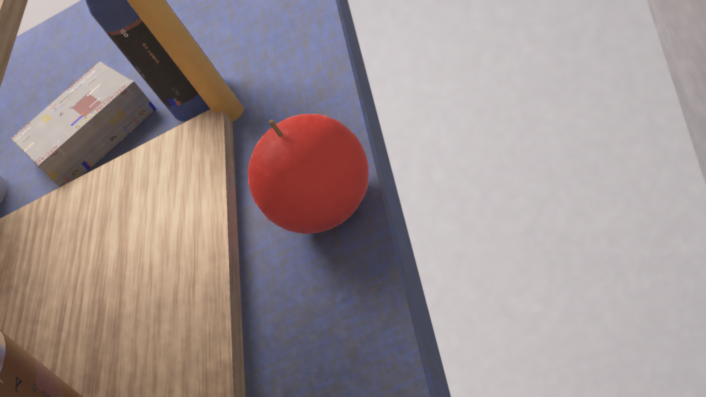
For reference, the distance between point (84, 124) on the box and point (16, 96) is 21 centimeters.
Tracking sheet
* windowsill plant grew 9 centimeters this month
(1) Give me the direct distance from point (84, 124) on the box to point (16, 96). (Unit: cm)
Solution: It's 21 centimetres, as stated.
